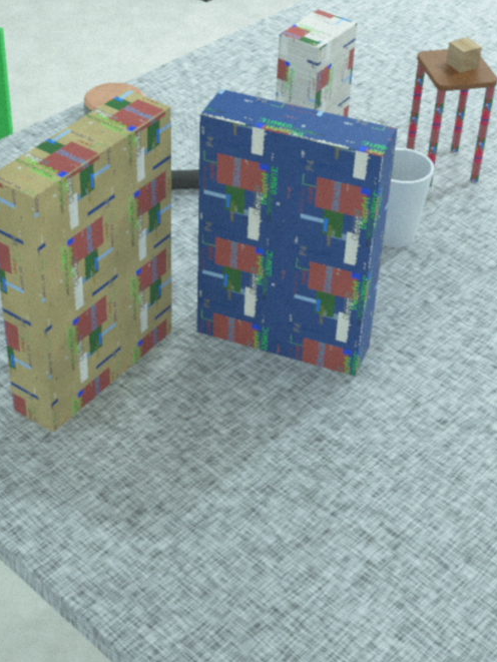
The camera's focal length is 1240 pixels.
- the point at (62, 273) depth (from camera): 1151 millimetres
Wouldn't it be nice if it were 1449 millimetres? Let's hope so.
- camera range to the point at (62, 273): 1151 millimetres
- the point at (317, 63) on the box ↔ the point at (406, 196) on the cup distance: 246 millimetres
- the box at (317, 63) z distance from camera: 1578 millimetres
